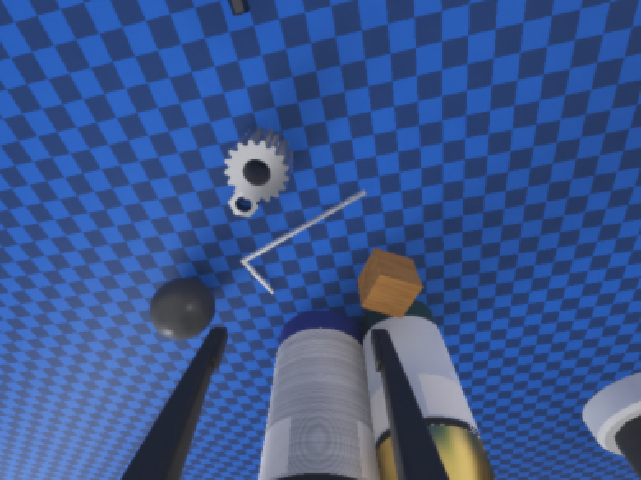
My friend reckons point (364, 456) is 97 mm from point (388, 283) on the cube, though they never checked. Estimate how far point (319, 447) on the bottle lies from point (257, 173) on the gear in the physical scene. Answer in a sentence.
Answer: A string stretched from point (257, 173) on the gear to point (319, 447) on the bottle would measure 122 mm.
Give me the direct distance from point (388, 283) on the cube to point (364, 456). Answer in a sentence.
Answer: Measured in 3D, the distance from point (388, 283) on the cube to point (364, 456) is 77 mm.
